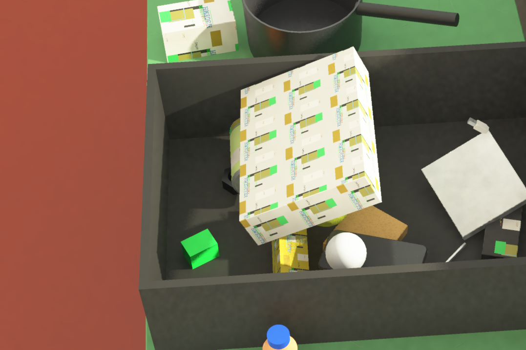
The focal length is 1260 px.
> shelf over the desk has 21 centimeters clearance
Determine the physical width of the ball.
5 centimeters
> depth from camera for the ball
171 centimeters
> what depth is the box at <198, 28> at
207 centimeters
